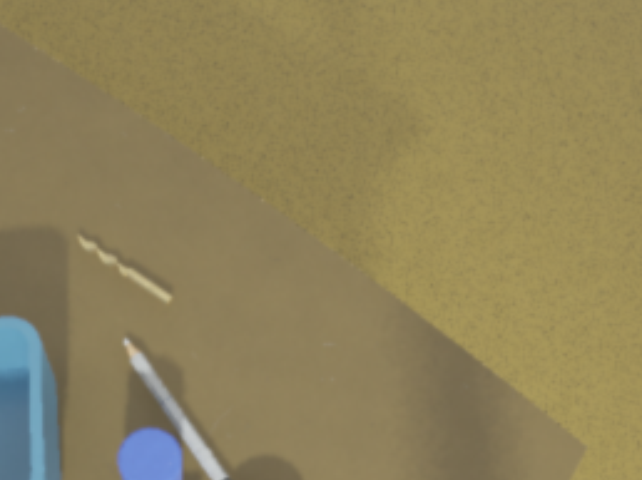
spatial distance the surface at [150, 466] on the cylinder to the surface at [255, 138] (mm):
1225
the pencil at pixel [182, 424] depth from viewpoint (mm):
427
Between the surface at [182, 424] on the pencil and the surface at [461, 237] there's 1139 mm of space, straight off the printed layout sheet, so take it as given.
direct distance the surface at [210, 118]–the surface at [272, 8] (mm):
537
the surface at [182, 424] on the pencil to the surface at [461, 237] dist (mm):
1139
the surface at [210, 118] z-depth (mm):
1553
